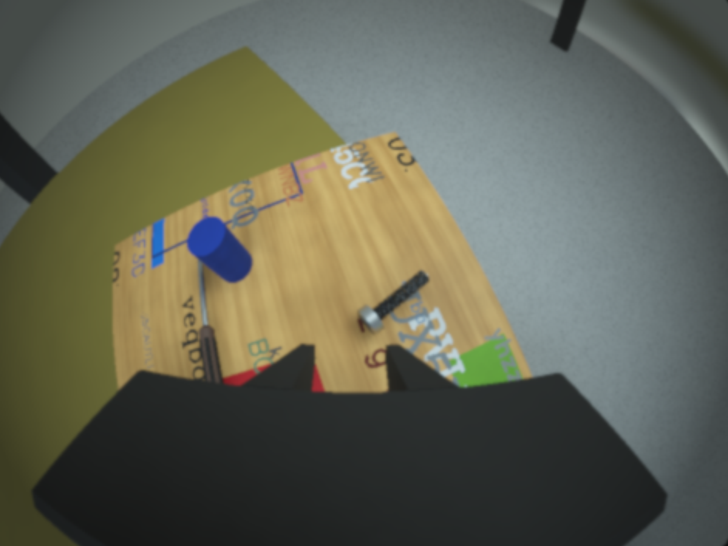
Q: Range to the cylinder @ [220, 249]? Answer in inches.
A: 6.2
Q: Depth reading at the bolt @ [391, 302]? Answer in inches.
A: 6.8
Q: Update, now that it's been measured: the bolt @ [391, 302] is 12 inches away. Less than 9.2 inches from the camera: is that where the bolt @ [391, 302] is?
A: no
